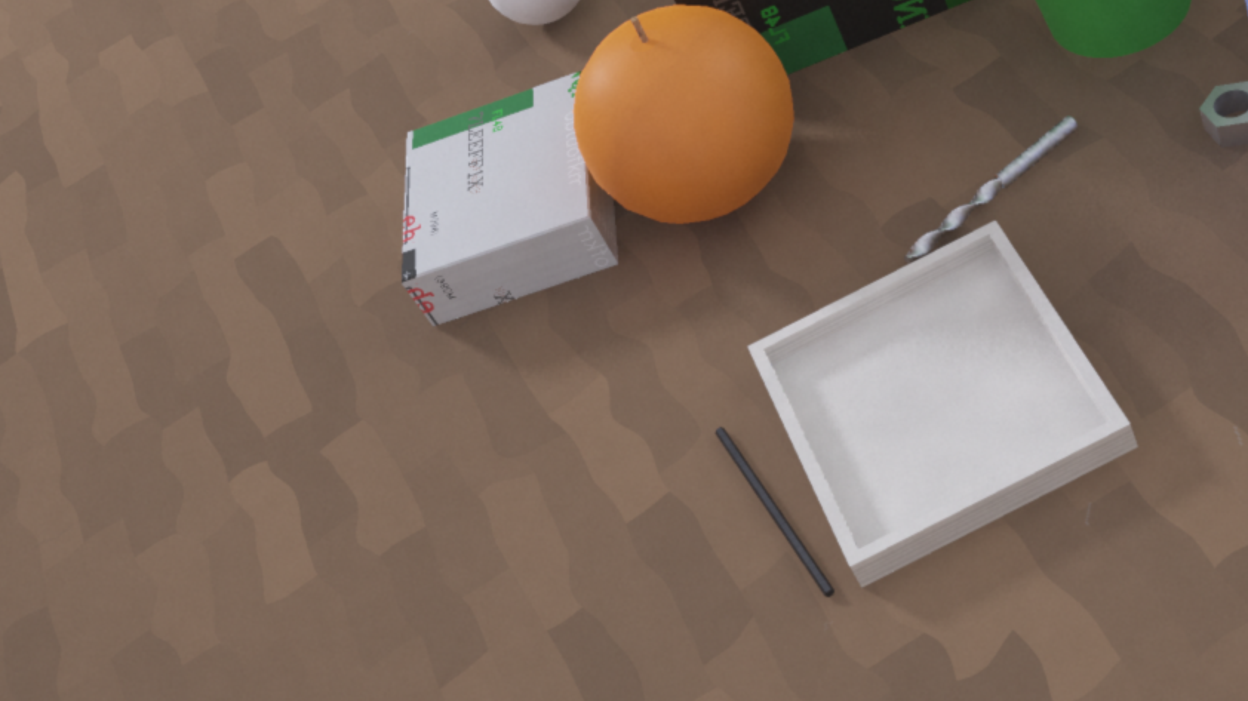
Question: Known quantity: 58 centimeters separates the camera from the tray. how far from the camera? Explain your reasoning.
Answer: Depth ≈ 58.0 cm (given)
Answer: 58.0 cm
